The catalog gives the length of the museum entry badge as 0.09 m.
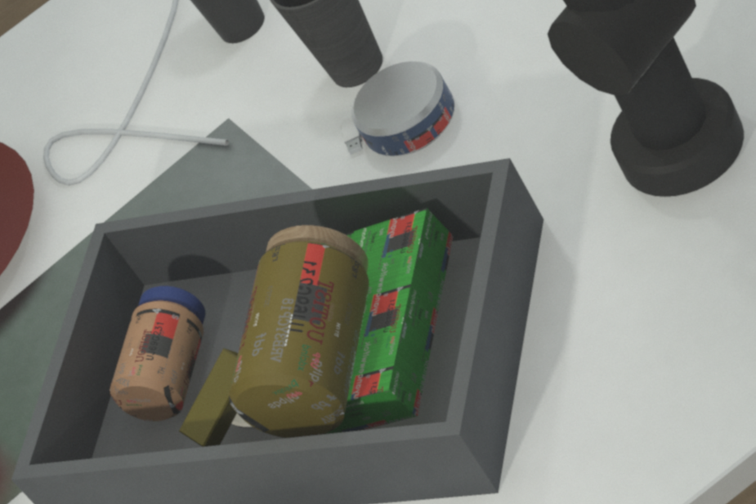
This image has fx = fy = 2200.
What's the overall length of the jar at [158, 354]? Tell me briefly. Around 0.11 m, longest side.
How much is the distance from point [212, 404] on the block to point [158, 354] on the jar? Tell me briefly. Approximately 0.08 m.
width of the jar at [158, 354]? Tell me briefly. Approximately 0.06 m.
